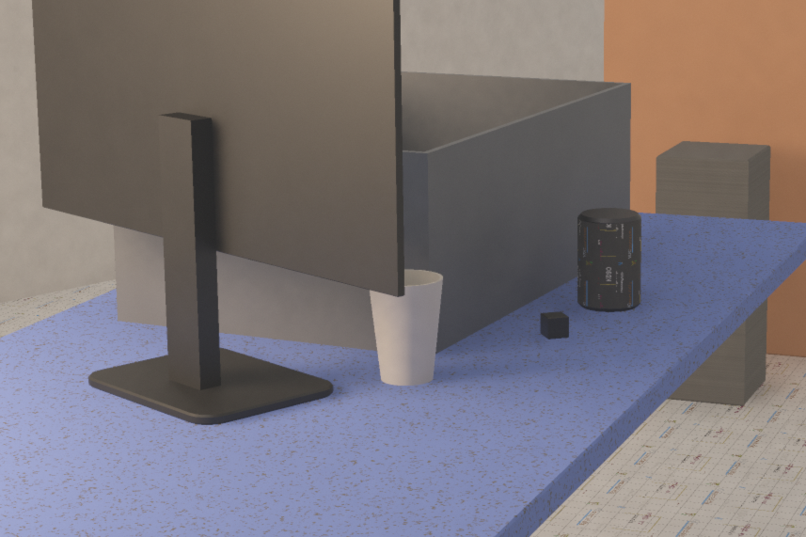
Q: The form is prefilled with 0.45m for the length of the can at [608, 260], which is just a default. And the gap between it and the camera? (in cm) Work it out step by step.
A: Physical span ≈ 12.0 cm
Opposite edges: (609, 208), (609, 311)
Span in pixels = 311 - 208 = 103 px
Focal length ≈ 2050 px
Distance = focal length * physical span / span in pixels = 2050 * 12.0 / 103 = 238.8 cm
